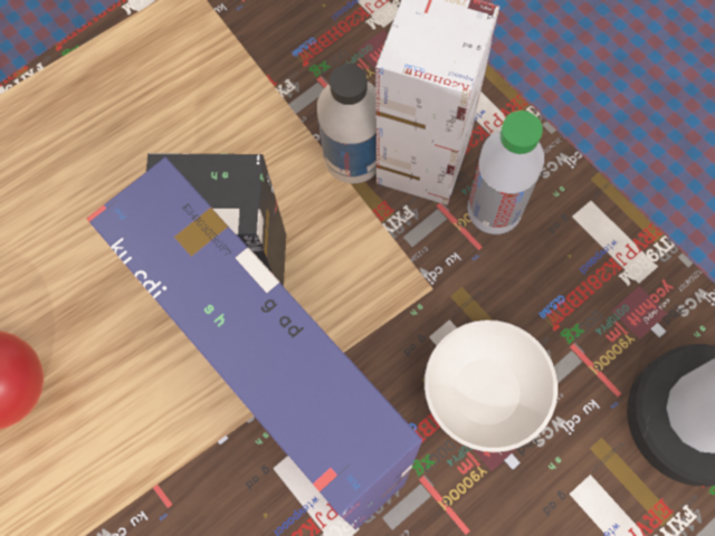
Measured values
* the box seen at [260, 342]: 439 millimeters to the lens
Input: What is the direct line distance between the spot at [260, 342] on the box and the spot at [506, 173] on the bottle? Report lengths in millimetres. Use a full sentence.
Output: In the real scene, the spot at [260, 342] on the box and the spot at [506, 173] on the bottle are separated by 307 millimetres, point to point.
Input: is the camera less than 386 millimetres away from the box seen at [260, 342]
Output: No.
